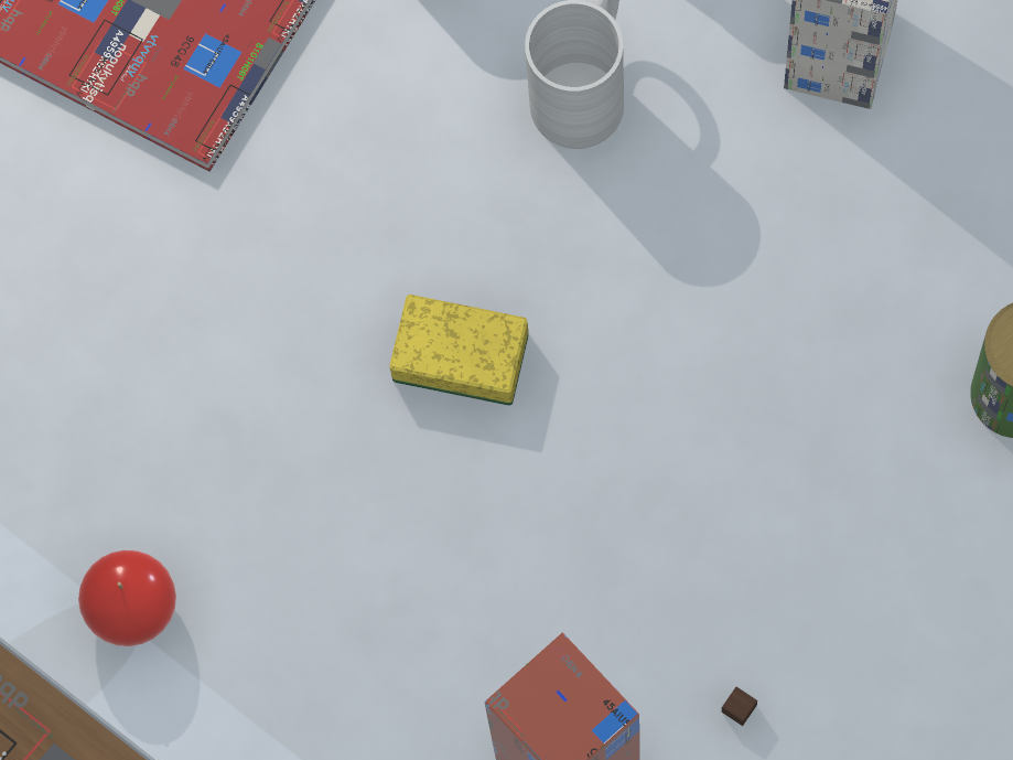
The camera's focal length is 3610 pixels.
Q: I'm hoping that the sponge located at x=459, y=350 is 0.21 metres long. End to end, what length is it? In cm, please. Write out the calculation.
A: Depth: about 255.2 cm
Edge pixels: (397, 337), (521, 362)
Size in the image = sqrt((521 - 397)^2 + (362 - 337)^2) = 126 px
Real size = depth * size in the image / focal length = 255.2 * 126 / 3610 = 8.9 cm
